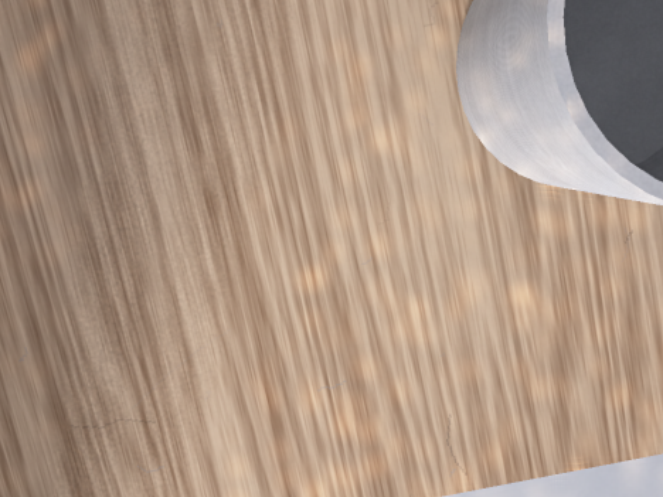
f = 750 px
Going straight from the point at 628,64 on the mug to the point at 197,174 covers 133 mm.
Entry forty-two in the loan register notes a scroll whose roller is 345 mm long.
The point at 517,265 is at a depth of 240 mm.
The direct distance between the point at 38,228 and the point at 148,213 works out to 35 mm.
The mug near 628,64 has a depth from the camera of 228 mm.
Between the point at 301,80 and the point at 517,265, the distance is 89 mm.
